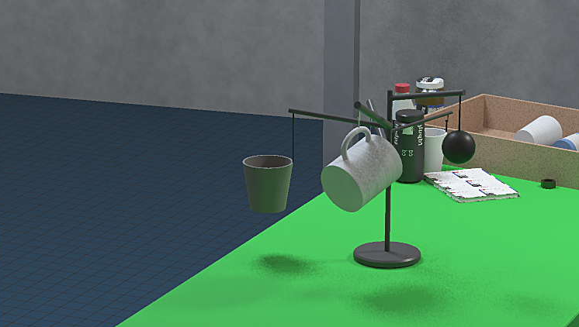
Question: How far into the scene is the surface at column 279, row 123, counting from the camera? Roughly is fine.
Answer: approximately 24 ft

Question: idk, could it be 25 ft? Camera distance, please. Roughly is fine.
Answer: approximately 24 ft

